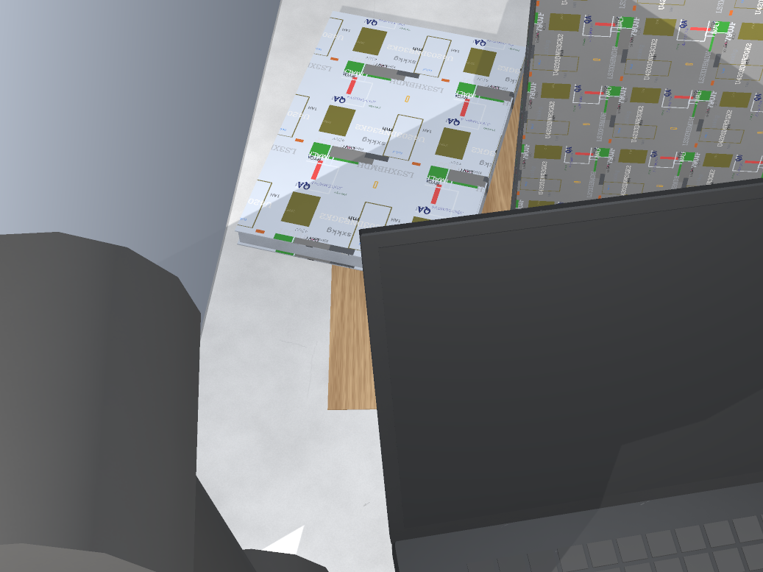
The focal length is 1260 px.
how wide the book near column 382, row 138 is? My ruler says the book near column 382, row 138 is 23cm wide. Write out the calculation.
Actual size ≈ 23.0 cm (from the question)
There's nothing to calculate: the width is 23.0 cm.
